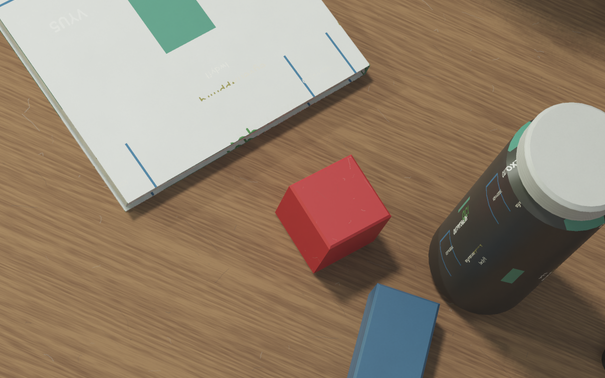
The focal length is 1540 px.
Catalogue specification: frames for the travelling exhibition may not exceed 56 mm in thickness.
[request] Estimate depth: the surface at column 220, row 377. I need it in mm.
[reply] 793 mm
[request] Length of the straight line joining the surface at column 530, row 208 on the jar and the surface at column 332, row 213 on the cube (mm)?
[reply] 122 mm
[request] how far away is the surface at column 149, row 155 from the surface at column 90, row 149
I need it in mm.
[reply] 32 mm
